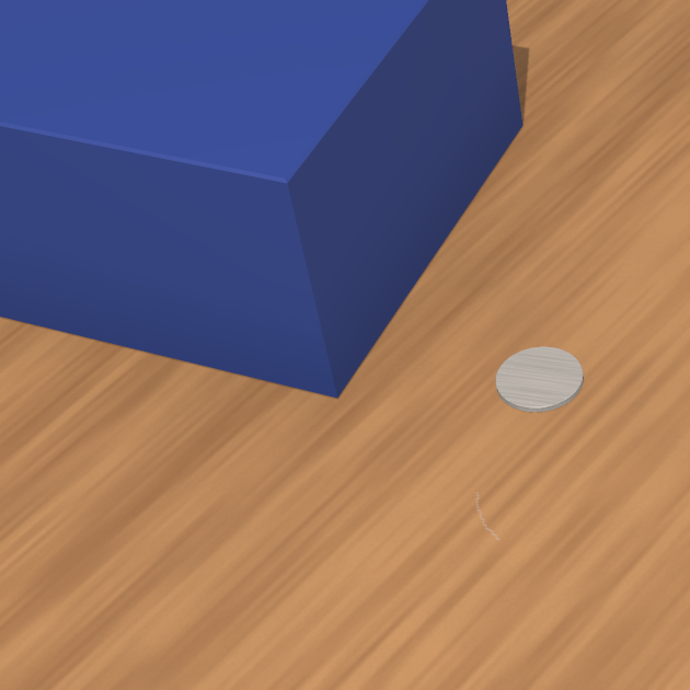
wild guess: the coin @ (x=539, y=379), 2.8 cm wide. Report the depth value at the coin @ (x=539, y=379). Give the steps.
Real span ≈ 2.4 cm
Opposite edges: (495, 379), (583, 379)
Span in pixels = 583 − 495 = 88 px
Focal length ≈ 2110 px
Depth = focal length × real span ÷ span in pixels = 2110 × 2.4 ÷ 88 = 57.5 cm
